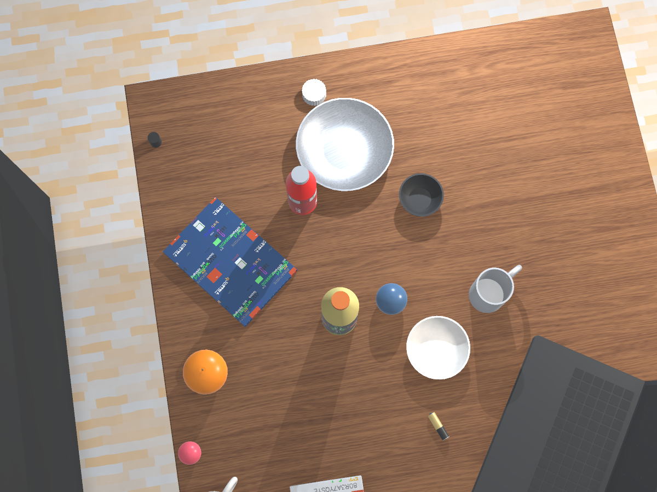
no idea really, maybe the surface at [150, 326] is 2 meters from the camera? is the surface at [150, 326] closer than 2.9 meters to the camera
Yes.

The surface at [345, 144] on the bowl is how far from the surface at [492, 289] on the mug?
About 0.39 meters.

